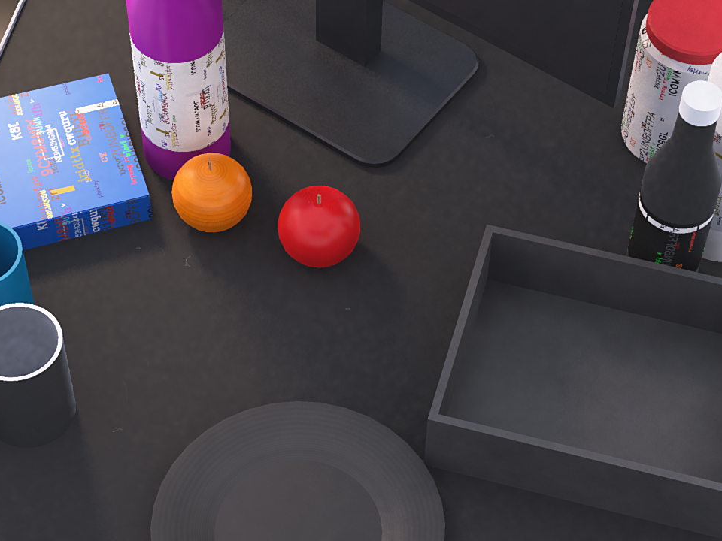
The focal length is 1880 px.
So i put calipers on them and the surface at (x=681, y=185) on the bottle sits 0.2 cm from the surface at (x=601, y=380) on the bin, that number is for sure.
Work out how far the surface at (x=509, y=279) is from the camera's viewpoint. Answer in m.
It's roughly 1.6m from the lens.

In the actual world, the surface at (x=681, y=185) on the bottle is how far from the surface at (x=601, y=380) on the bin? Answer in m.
Roughly 0.2m. The 0.2 cm figure must have the wrong number or unit.

